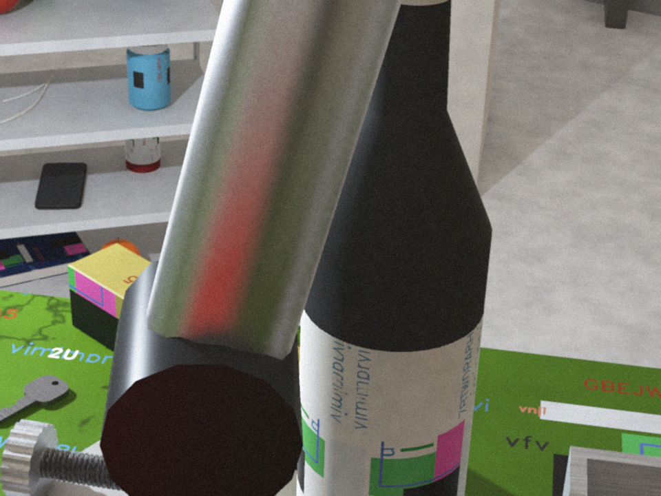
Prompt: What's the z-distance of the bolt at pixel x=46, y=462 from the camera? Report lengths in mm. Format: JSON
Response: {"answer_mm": 654}

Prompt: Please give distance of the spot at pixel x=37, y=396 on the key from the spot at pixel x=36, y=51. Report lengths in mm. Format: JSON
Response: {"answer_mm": 1162}

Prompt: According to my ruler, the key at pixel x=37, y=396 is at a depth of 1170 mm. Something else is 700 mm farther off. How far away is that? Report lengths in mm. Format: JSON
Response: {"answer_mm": 1870}

